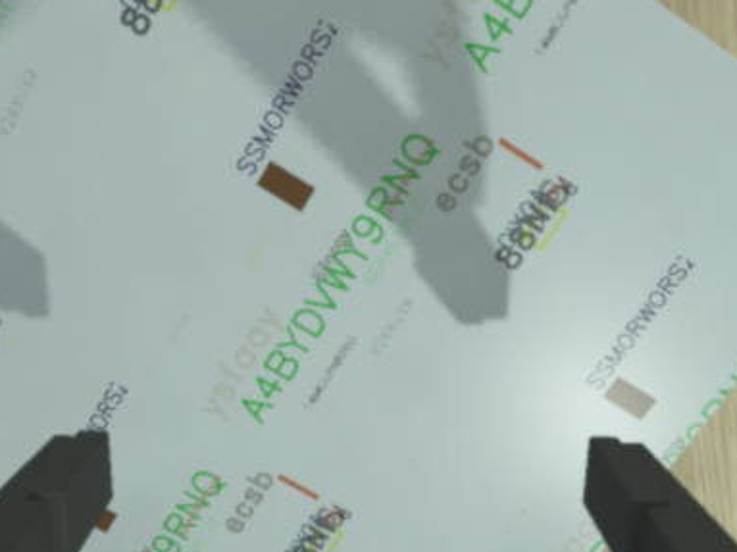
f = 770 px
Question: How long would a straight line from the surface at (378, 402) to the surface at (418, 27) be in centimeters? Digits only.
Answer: 9.7

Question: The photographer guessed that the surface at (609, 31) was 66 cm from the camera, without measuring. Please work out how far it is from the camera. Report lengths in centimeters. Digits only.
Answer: 18.8

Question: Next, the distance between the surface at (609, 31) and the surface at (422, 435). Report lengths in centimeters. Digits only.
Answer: 11.3

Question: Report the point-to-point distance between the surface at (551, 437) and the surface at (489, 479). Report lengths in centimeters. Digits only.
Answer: 2.1

